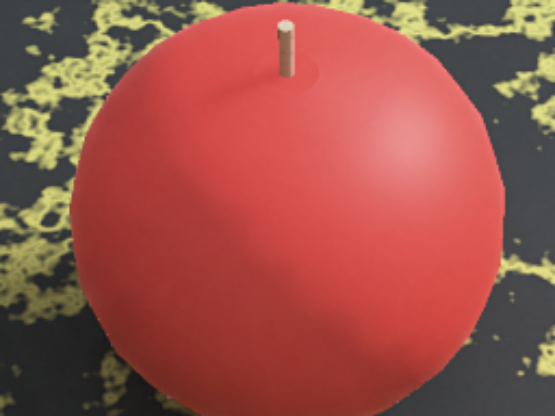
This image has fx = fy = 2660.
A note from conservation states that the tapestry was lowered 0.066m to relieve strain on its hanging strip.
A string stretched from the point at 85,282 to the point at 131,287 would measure 0.017m.
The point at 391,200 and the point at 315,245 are 0.014m apart.
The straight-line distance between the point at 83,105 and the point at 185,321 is 0.105m.
